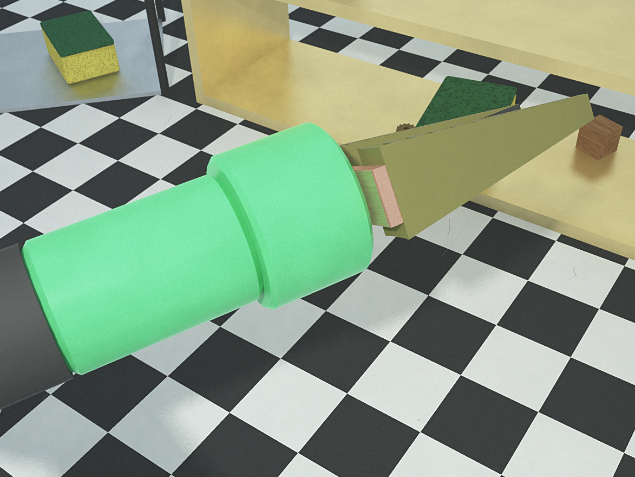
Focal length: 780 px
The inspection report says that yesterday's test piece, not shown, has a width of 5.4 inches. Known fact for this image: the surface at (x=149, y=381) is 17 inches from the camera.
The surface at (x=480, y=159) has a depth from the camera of 9 inches.
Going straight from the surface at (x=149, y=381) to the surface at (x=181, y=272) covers 9.4 inches.
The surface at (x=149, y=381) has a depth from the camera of 17 inches.
